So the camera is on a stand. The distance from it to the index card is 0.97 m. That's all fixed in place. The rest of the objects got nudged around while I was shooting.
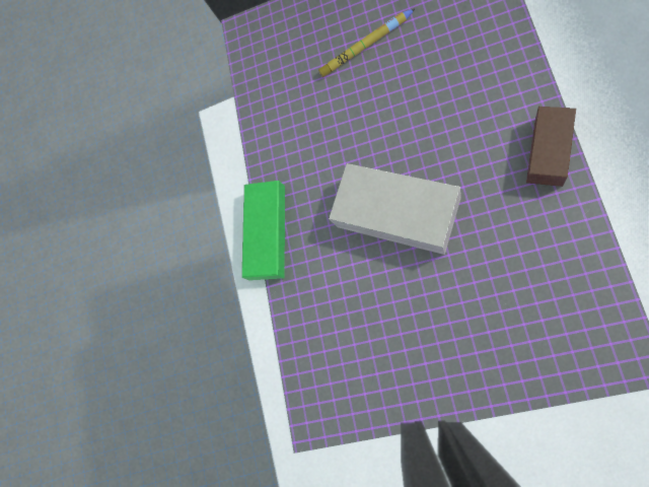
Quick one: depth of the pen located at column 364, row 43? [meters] 0.536
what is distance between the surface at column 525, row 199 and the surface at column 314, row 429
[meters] 0.296
